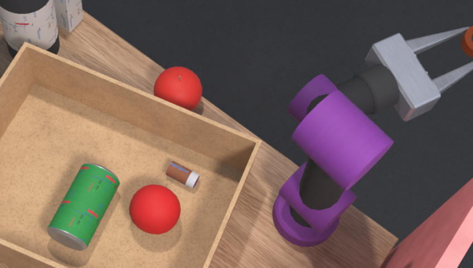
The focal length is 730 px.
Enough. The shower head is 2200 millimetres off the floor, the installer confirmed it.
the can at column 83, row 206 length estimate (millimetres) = 131
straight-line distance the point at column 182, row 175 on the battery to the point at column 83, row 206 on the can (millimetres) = 171
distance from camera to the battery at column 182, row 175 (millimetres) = 1177
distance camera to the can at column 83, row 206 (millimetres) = 1090
